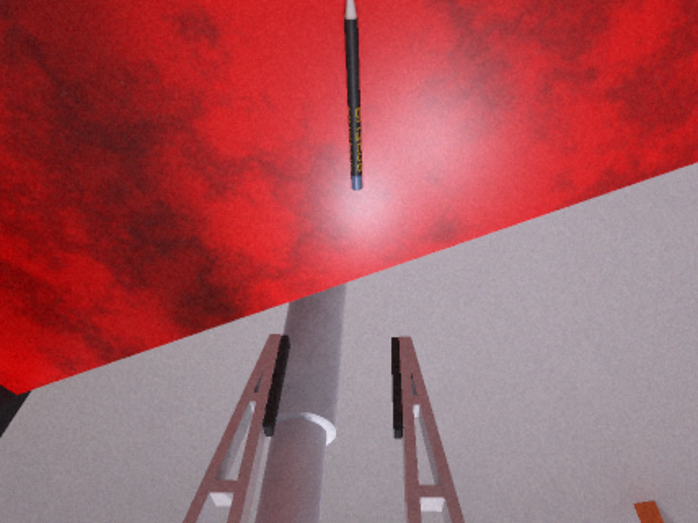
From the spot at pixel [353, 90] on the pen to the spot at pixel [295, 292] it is 20.6 cm.
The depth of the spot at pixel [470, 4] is 27.6 cm.
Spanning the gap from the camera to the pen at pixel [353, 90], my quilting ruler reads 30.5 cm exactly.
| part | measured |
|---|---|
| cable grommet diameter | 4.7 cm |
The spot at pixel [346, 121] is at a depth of 32.8 cm.
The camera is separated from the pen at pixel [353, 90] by 30.5 cm.
